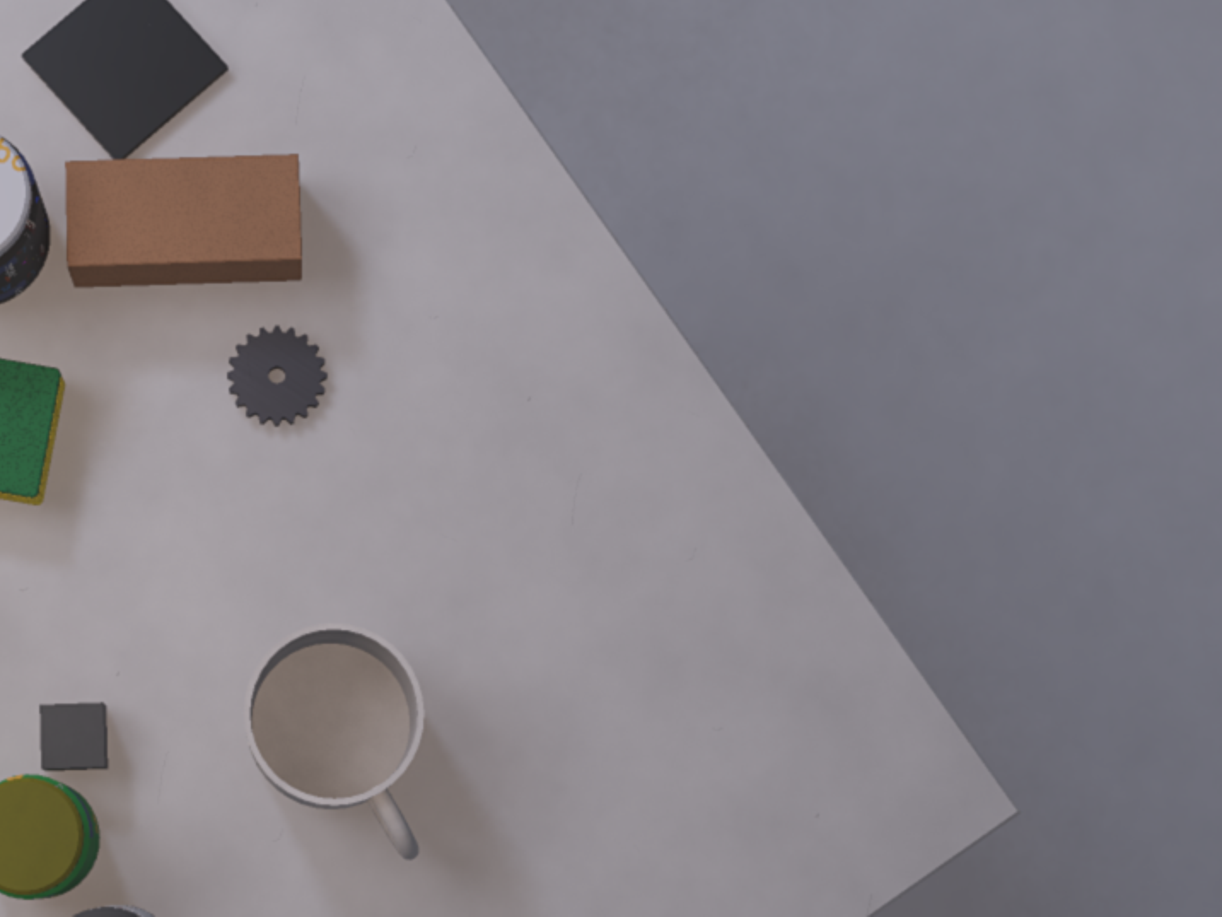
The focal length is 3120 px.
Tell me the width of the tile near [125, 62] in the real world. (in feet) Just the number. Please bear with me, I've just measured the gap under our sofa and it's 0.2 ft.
0.3
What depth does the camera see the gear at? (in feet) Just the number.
5.5
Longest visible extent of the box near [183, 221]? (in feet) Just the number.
0.4
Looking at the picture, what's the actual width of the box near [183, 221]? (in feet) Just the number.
0.2
